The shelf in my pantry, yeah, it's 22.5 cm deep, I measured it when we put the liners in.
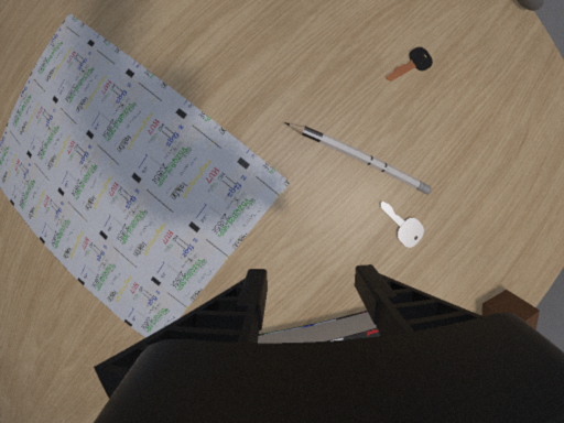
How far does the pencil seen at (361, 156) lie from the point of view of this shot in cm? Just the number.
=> 20.4
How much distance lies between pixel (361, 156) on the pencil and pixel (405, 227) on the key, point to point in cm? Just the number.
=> 7.3
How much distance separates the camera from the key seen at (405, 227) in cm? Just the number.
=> 21.9
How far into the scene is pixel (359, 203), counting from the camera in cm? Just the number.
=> 21.8
